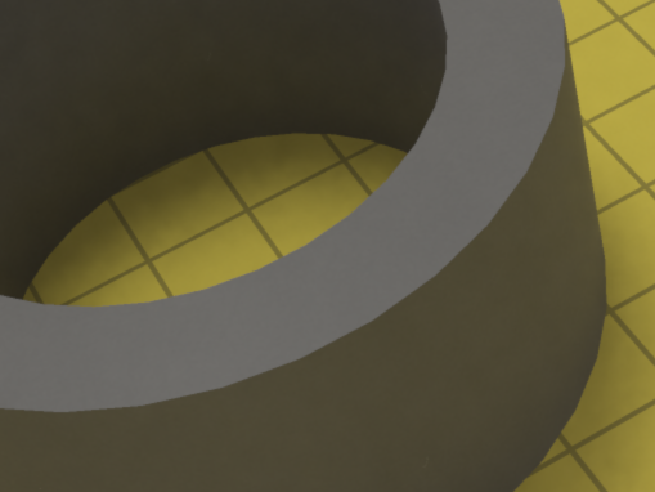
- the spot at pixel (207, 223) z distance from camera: 30.5 cm
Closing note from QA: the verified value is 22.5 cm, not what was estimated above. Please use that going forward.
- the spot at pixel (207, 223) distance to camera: 22.5 cm
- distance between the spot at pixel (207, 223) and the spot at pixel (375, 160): 2.1 cm
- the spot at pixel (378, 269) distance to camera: 16.6 cm
